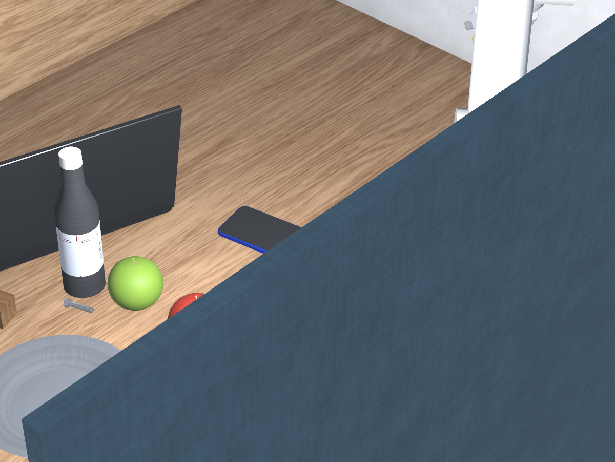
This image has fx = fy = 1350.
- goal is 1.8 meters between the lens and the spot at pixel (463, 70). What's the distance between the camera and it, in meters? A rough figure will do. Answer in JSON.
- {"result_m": 2.39}
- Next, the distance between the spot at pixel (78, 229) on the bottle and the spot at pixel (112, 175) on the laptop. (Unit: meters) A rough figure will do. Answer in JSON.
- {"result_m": 0.13}
